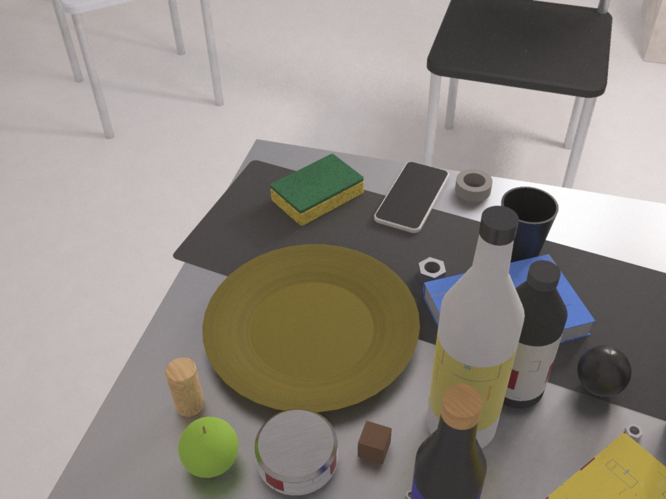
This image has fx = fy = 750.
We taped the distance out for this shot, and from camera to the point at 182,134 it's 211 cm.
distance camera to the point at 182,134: 211 cm.
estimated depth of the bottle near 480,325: 57 cm.
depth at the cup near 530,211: 85 cm.
